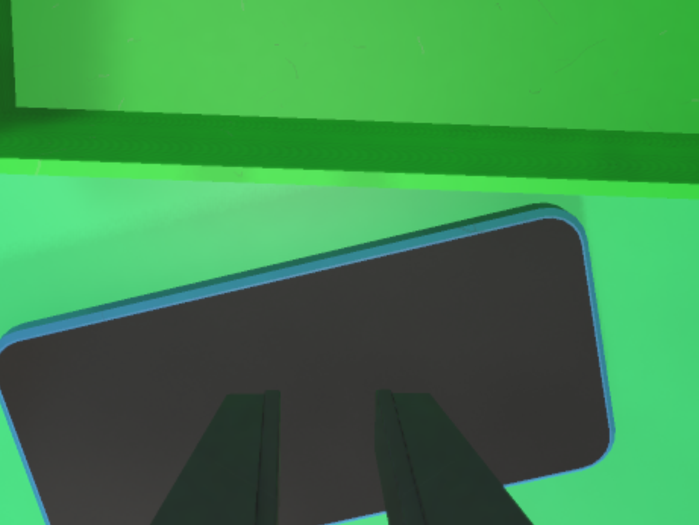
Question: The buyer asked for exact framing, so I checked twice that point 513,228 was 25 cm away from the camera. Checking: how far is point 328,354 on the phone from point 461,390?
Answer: 4.5 cm

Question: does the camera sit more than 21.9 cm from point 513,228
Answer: yes

